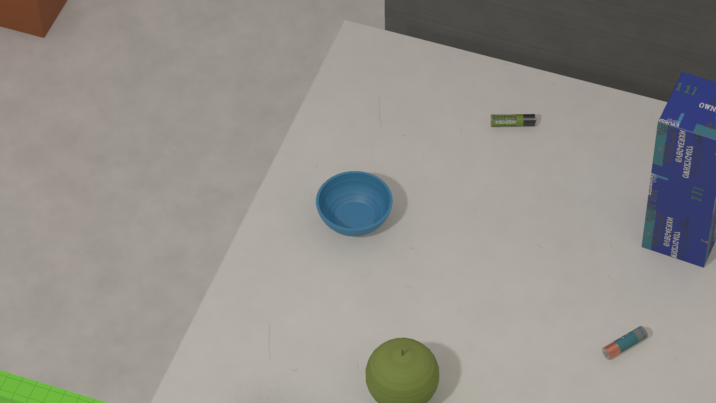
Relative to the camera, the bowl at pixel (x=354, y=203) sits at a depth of 250 cm.
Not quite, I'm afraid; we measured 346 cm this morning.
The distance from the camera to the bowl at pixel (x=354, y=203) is 346 cm.
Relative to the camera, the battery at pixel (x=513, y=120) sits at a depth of 354 cm.
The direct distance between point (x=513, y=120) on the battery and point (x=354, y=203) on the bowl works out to 29 cm.
